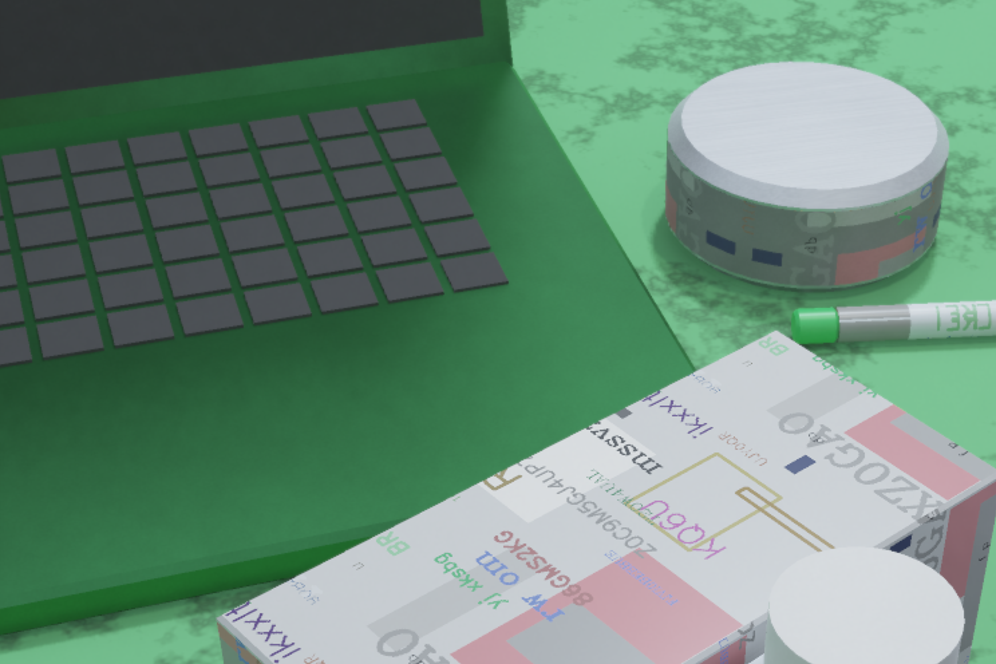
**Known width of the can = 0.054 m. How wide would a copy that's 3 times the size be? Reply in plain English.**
That would be 0.162 m.

